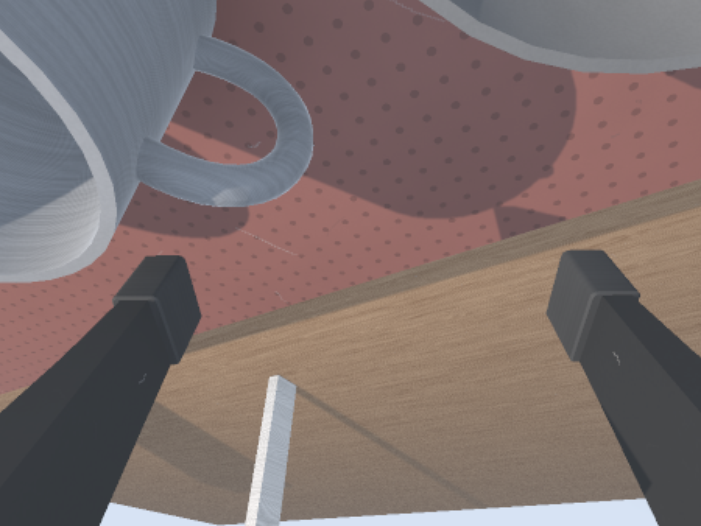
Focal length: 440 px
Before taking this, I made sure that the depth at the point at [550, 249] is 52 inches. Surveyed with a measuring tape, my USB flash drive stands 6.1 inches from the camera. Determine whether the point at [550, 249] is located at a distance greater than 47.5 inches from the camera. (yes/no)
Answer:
yes
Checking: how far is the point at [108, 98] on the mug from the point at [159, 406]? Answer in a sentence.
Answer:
A straight line from the point at [108, 98] on the mug to the point at [159, 406] would be 109 inches long.
